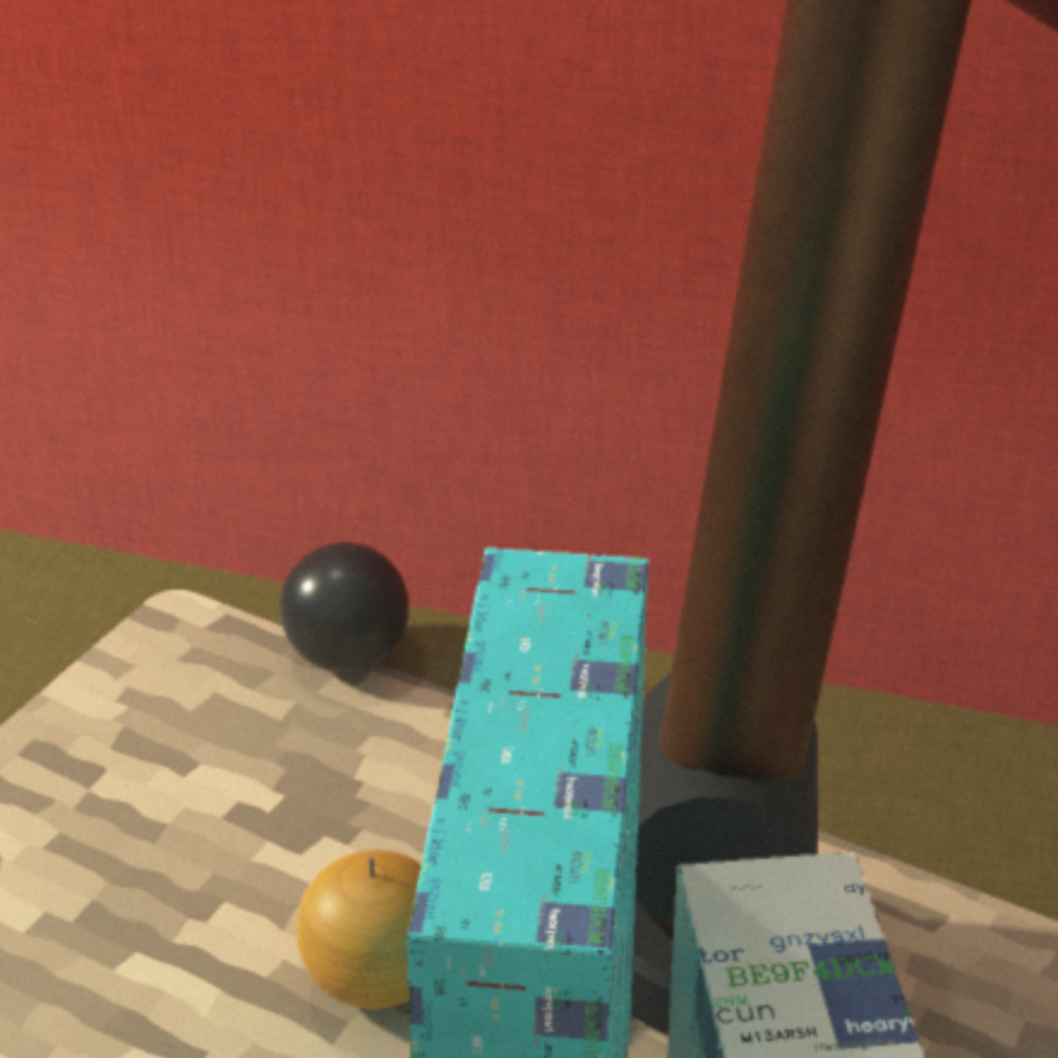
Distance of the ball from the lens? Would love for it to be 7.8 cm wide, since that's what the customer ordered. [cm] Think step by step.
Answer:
Real size ≈ 6.5 cm
Edge pixels: (279, 606), (409, 606)
Size in the image = 409 - 279 = 130 px
Focal length ≈ 2210 px
Distance = focal length · real size / size in the image = 2210 · 6.5 / 130 = 110.5 cm
